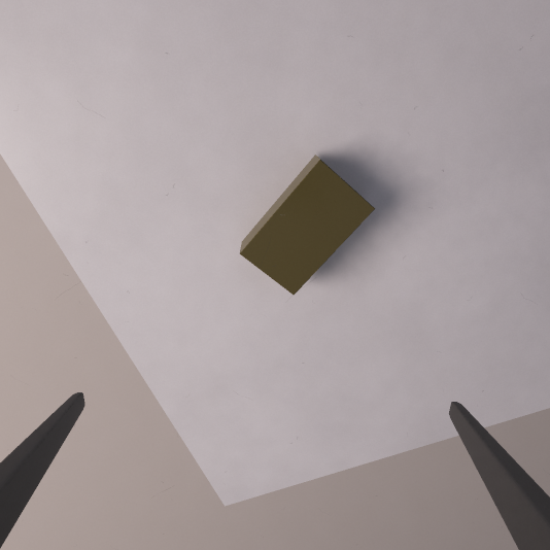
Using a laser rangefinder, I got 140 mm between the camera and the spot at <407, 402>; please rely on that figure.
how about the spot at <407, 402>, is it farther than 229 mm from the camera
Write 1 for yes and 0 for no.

0

